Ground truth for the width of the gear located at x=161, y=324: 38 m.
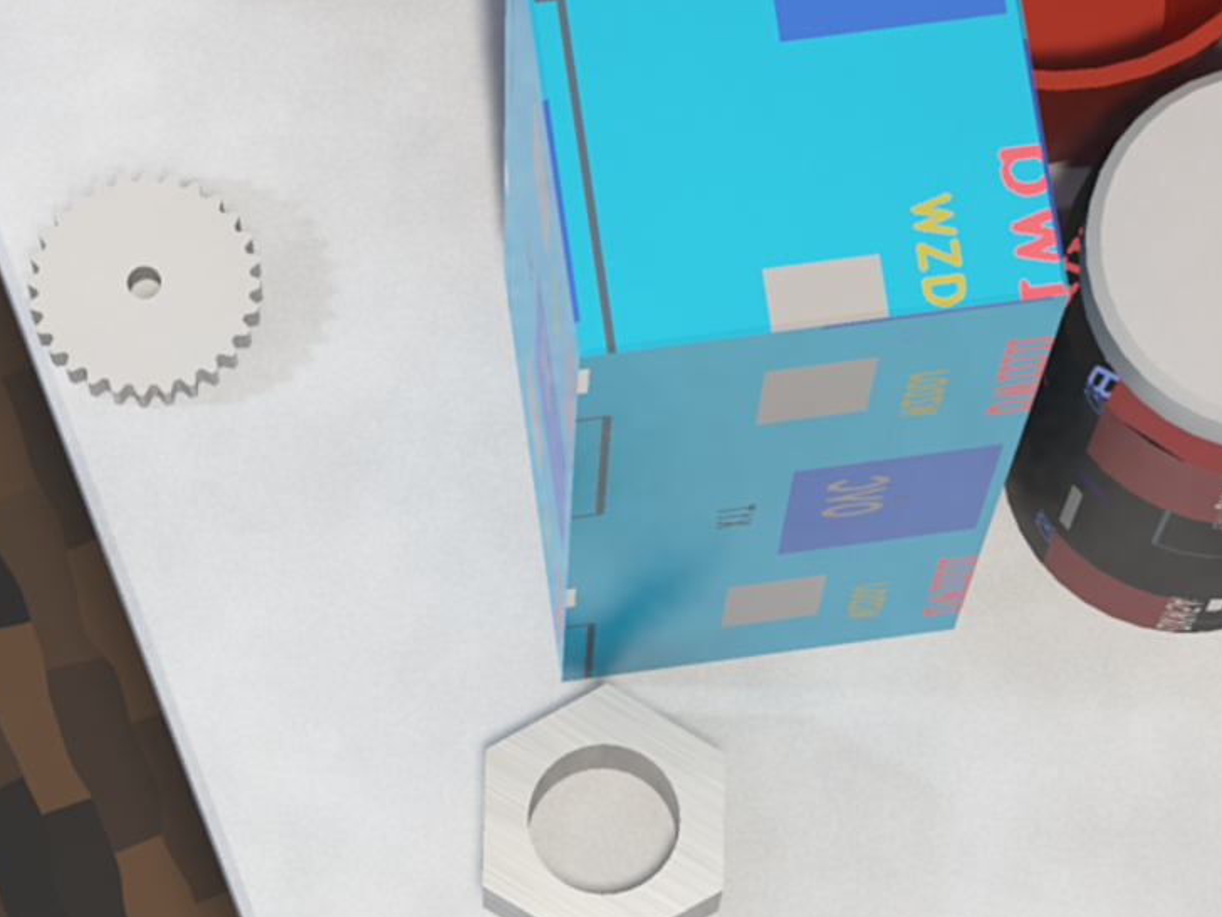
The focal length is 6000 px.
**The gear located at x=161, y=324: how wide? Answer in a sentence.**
Roughly 38 mm. The 38 m figure must have the wrong number or unit.

